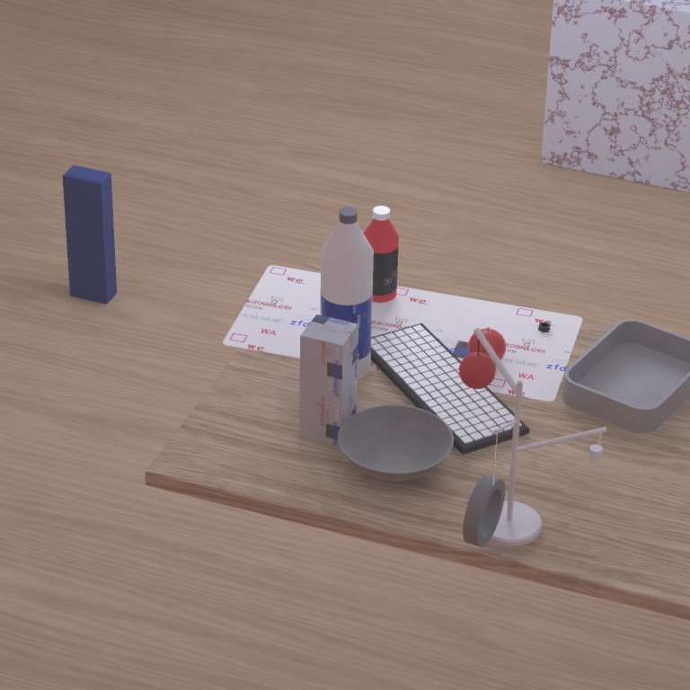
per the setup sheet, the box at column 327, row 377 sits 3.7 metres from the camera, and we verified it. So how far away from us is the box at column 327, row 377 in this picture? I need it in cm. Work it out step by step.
Distance from the camera ≈ 370.0 cm (given)
Answer: 370.0 cm
